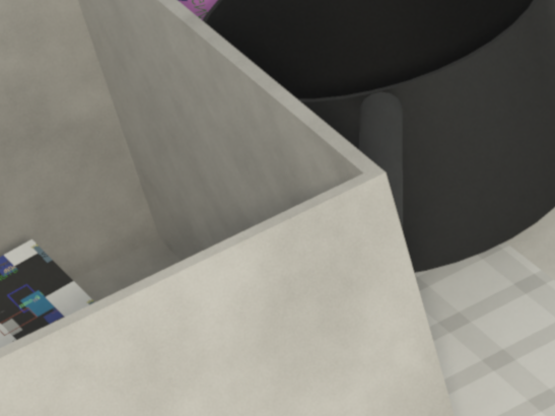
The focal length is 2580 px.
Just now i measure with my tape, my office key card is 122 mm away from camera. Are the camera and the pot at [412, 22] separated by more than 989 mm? yes
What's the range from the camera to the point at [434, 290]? 1370 mm or so.
